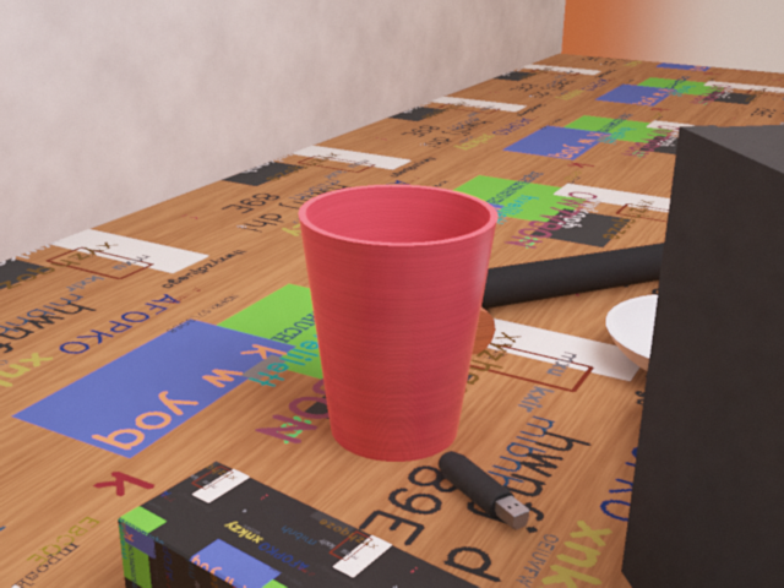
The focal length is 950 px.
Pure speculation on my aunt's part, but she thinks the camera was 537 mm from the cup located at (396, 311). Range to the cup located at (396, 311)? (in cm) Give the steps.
Actual size ≈ 7.0 cm
Edges: (315, 323), (477, 323)
Size in the image = 477 - 315 = 162 px
Distance = focal length * actual size / size in the image = 950 * 7.0 / 162 = 41.0 cm
